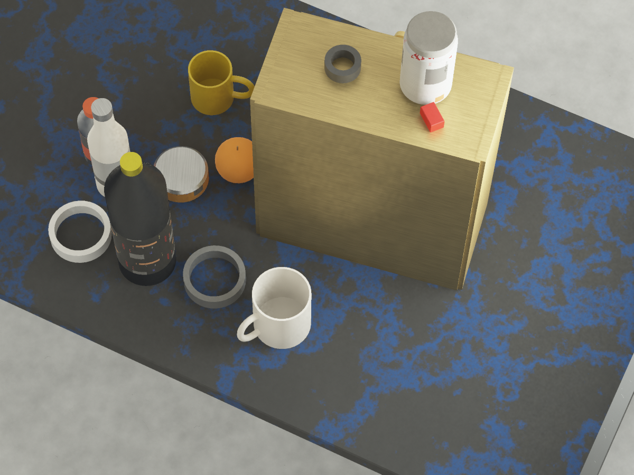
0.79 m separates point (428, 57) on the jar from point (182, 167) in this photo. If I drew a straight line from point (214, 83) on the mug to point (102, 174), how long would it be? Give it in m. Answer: About 0.35 m
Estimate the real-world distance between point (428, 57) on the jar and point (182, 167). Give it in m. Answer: 0.79 m
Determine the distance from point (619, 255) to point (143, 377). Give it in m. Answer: About 1.48 m
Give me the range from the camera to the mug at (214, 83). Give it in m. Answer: About 3.88 m
